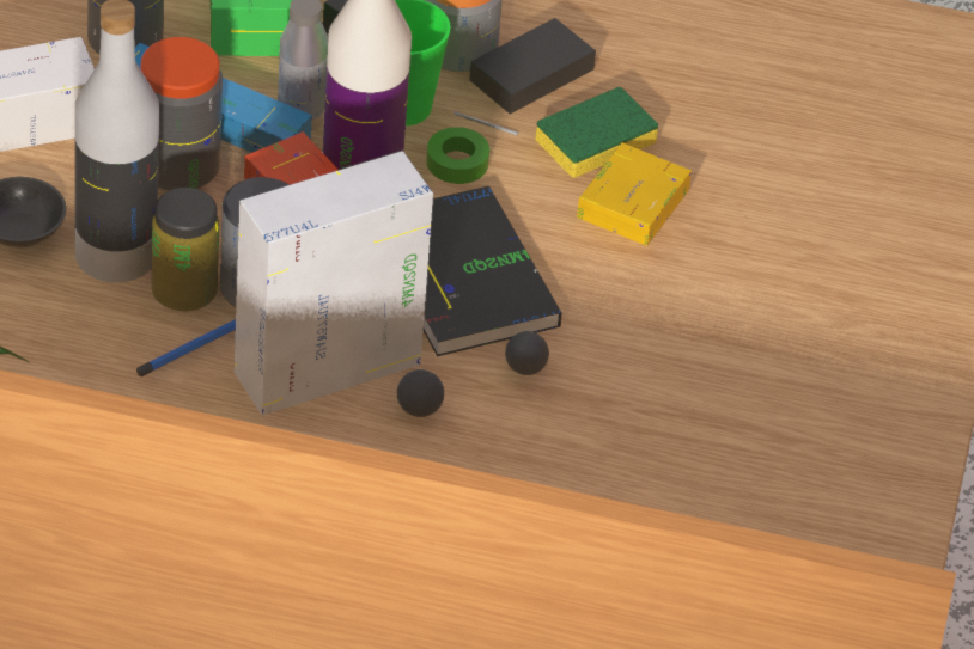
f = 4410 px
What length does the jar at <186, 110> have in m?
approx. 0.15 m
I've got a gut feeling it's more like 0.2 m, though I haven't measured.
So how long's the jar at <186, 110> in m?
approx. 0.15 m
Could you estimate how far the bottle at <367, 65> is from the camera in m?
approx. 4.01 m
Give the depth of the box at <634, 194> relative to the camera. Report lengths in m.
approx. 4.12 m
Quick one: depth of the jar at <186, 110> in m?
approx. 4.08 m
